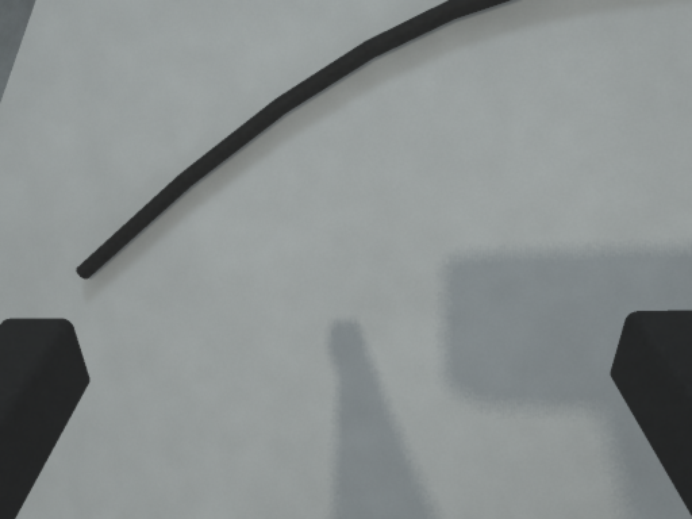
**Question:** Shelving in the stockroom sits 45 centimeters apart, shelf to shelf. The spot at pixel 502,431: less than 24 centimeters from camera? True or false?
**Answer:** true

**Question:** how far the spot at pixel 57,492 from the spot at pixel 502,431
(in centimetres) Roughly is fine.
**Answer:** 19

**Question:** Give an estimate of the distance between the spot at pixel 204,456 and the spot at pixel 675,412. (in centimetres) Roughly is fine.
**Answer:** 20

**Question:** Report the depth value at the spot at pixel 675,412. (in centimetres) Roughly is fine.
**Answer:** 6

